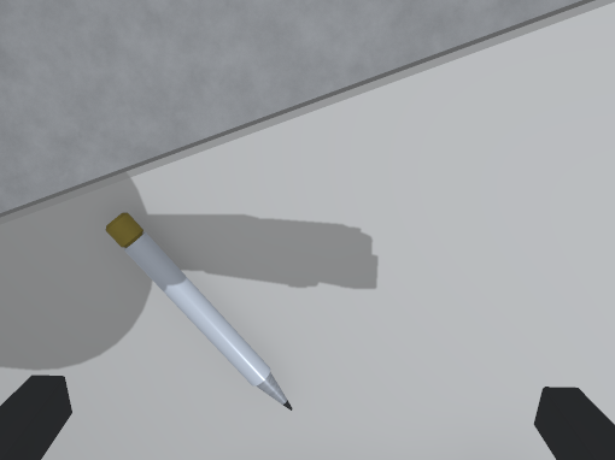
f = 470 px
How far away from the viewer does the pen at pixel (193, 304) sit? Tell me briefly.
The camera is 0.143 m from the pen at pixel (193, 304).
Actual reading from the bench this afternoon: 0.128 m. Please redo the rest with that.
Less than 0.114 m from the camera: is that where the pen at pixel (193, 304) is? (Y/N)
N
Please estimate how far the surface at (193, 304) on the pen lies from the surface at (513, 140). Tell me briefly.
Straight line: 0.096 m.
